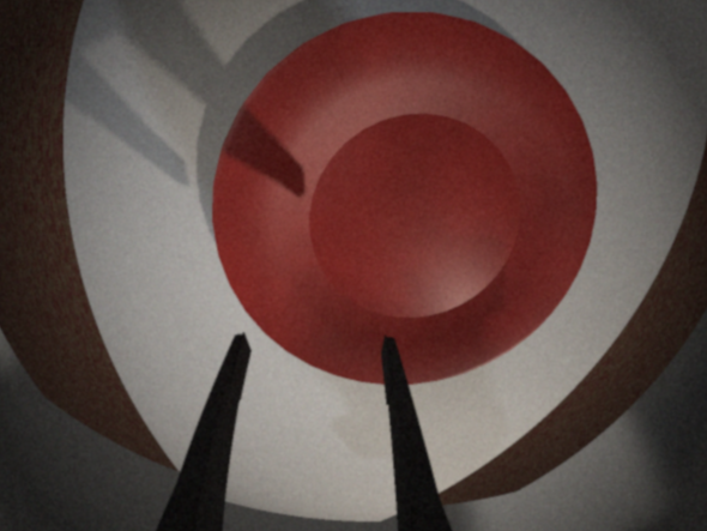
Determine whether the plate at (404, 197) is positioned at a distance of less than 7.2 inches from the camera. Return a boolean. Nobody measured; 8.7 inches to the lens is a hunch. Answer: true
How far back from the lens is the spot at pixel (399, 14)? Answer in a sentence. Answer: It's about 3.2 inches away.
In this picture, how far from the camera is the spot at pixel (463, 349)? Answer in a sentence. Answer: It's about 7 inches away.
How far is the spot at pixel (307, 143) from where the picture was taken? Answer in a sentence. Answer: The depth is 4.8 inches.
